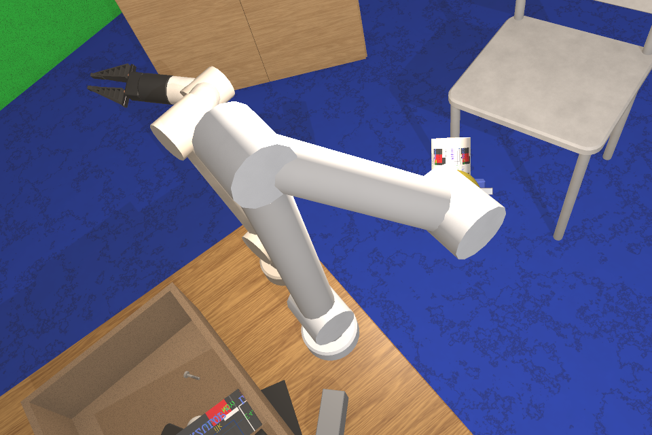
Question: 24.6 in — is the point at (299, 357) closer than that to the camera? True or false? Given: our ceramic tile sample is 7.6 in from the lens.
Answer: False.

